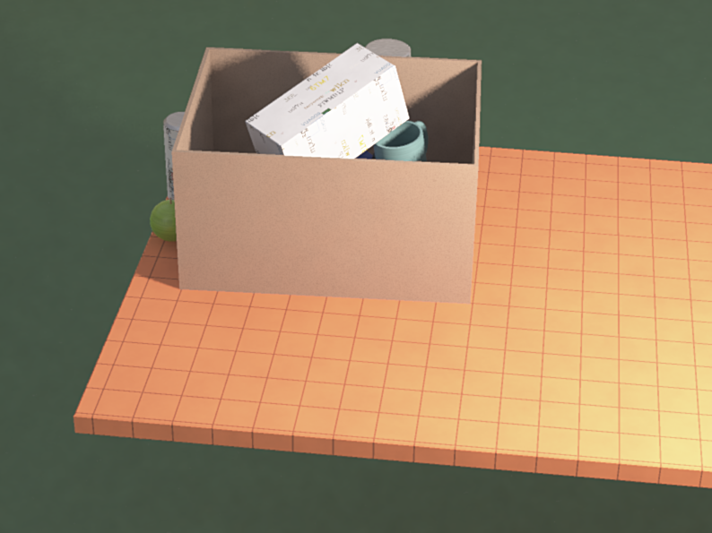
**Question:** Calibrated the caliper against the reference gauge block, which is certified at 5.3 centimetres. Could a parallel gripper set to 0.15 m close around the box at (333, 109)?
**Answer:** Yep.

